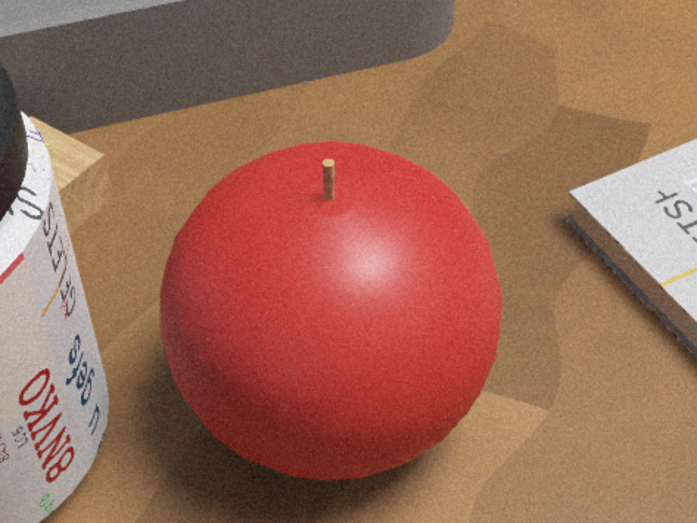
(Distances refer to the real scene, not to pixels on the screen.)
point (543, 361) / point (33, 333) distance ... 14.2 cm
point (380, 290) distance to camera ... 24.7 cm
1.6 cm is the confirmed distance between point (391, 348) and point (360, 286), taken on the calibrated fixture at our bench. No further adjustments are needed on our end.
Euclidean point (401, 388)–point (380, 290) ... 2.4 cm
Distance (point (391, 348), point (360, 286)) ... 1.6 cm
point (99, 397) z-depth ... 32 cm
